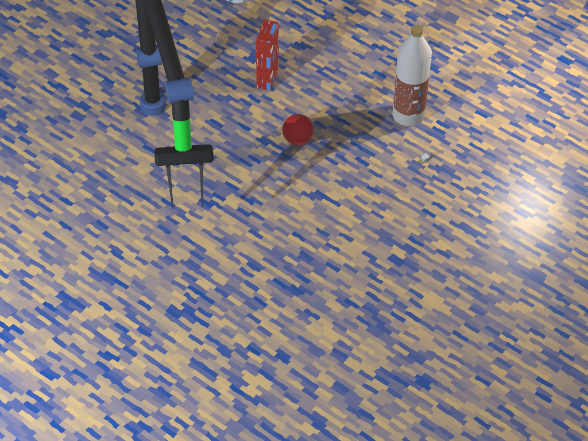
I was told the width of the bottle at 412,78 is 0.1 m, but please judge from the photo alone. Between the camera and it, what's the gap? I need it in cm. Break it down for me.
Physical size ≈ 8.7 cm
Endpoints: (395, 73), (428, 77)
Size in the image = √((428 - 395)² + (77 - 73)²) = 33 px
Focal length ≈ 1520 px
Distance = focal length · physical size / size in the image = 1520 · 8.7 / 33 = 400.7 cm
